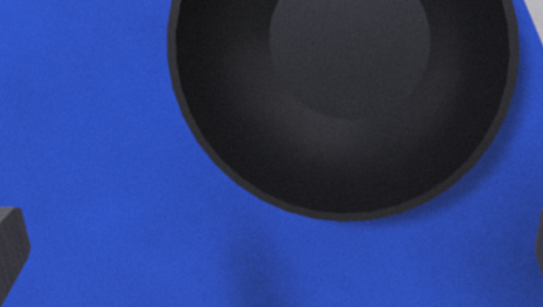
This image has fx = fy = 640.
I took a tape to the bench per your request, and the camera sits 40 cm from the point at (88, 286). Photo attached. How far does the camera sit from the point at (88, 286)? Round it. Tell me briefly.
Depth: 40 cm.
